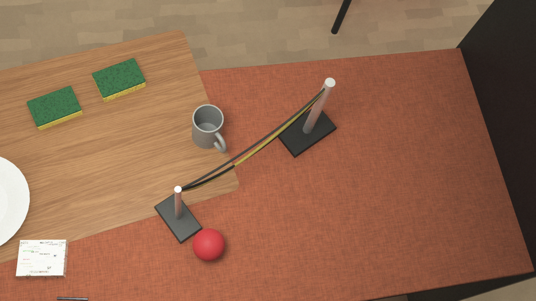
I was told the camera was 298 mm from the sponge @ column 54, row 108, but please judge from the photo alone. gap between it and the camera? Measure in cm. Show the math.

Real size ≈ 7.0 cm
Opposite edges: (49, 93), (60, 122)
Size in the image = √((60 − 49)² + (122 − 93)²) = 31 px
Focal length ≈ 590 px
Depth = focal length × real size / size in the image = 590 × 7.0 / 31 = 133.2 cm
